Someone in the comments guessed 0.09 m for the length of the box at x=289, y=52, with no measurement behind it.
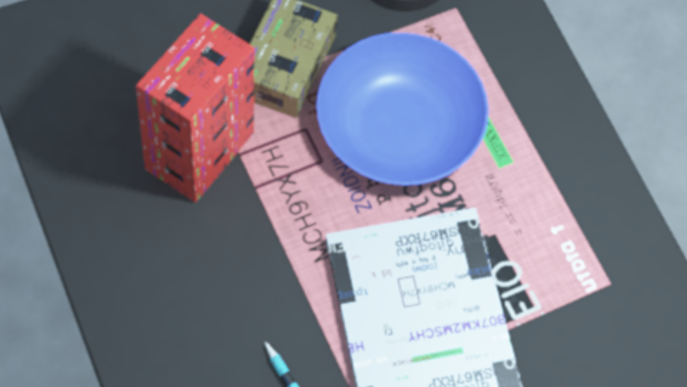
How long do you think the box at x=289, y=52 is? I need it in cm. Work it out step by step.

Depth ≈ 184.4 cm
Opposite edges: (262, 104), (309, 5)
Size in the image = √((309 − 262)² + (104 − 5)²) = 110 px
Focal length ≈ 1780 px
True size = depth × size in the image ÷ focal length = 184.4 × 110 ÷ 1780 = 11.4 cm
